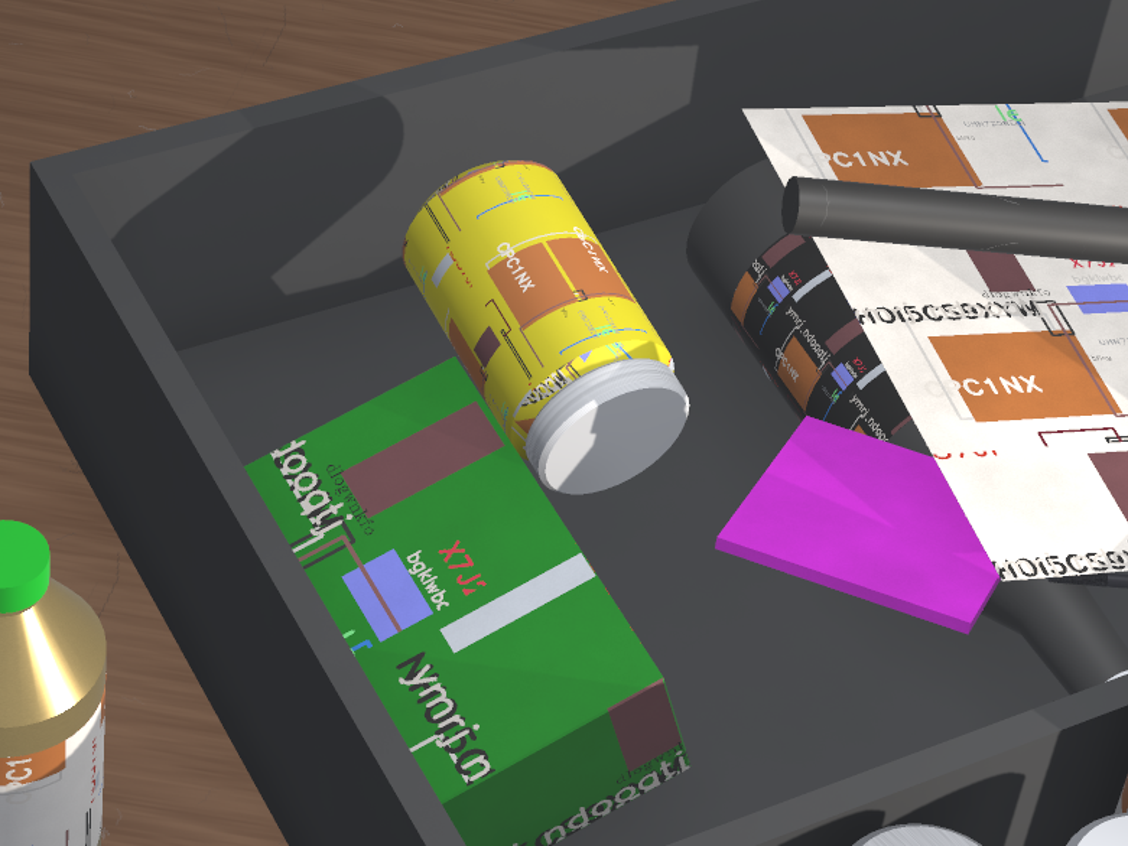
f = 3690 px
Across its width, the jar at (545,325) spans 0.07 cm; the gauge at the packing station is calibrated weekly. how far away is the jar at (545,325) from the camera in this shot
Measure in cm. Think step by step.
0.07 cm can't be right, so I'll go by the picture.
True size ≈ 6.8 cm
Endpoints: (470, 373), (621, 277)
Apparent size = √((621 - 470)² + (373 - 277)²) = 179 px
Depth = focal length × true size / apparent size = 3690 × 6.8 / 179 = 140.2 cm
